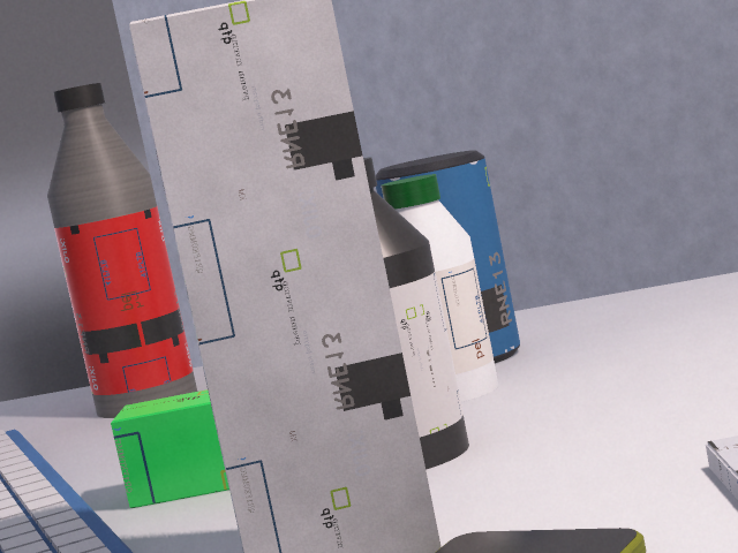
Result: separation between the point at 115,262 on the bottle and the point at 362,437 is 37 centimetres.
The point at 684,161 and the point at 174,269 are 210 centimetres apart.
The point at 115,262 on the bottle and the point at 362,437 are 37 centimetres apart.
